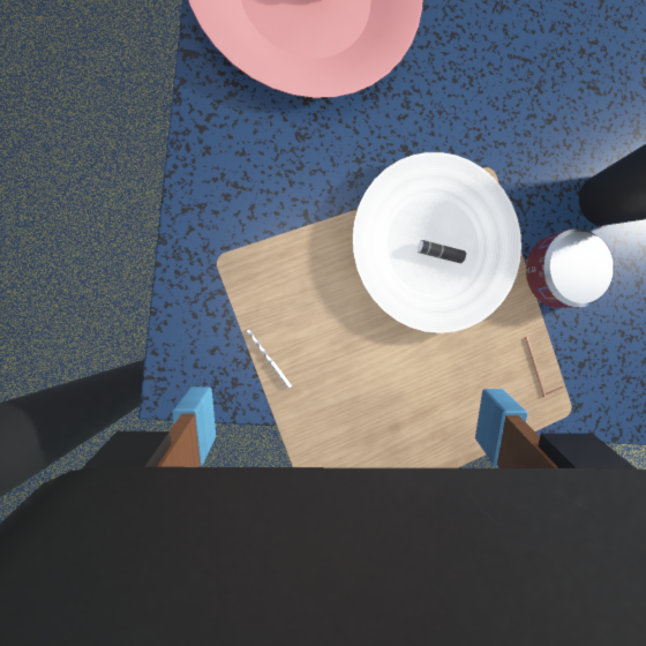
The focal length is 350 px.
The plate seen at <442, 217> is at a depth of 382 millimetres.
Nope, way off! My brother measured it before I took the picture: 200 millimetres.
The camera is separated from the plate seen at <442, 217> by 200 millimetres.
